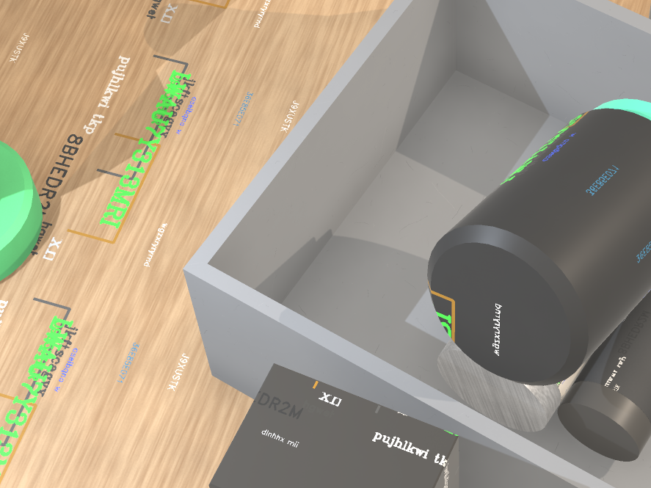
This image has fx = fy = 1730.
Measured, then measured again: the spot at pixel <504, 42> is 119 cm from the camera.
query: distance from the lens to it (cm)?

Depth: 119 cm.

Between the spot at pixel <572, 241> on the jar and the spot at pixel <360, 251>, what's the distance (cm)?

I get 27 cm.

